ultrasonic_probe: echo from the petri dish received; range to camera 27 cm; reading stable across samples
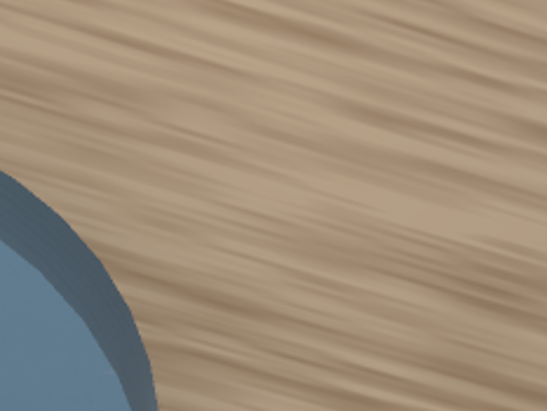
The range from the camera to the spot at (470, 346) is 19.7 cm.
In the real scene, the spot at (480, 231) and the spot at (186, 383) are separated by 5.6 cm, point to point.
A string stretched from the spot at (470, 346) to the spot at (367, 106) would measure 4.6 cm.
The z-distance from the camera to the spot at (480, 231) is 19 cm.
